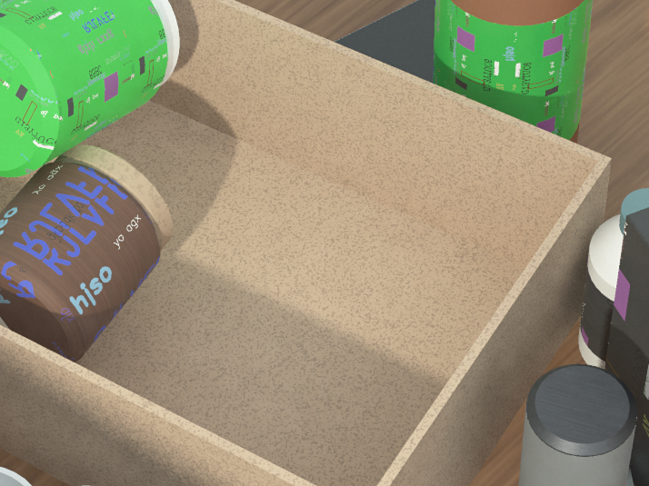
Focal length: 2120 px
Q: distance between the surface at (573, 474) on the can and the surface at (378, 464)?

163 mm

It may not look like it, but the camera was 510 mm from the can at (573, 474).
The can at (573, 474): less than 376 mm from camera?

Nope

